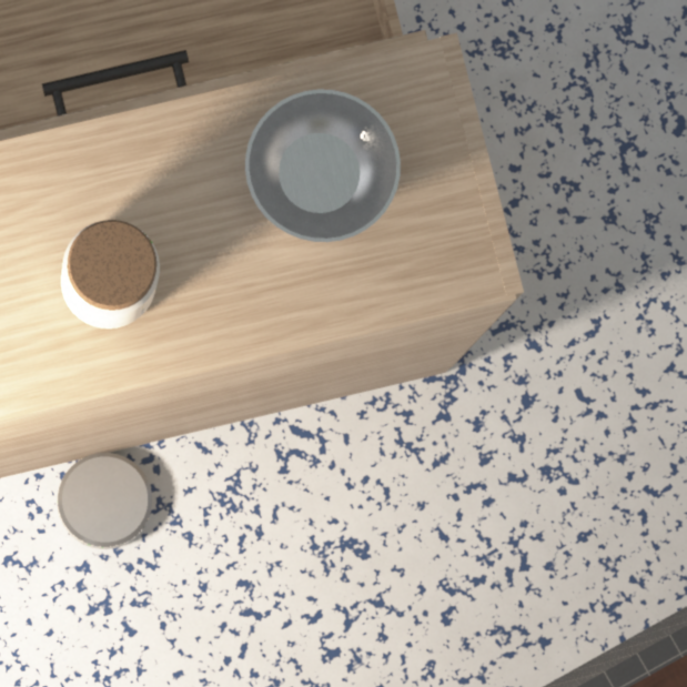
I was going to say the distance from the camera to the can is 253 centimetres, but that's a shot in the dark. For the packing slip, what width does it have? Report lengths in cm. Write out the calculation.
Depth ≈ 325.3 cm
Edge pixels: (57, 501), (151, 501)
Apparent span = 151 - 57 = 94 px
Focal length ≈ 3640 px
Actual span = depth * apparent span / focal length = 325.3 * 94 / 3640 = 8.4 cm
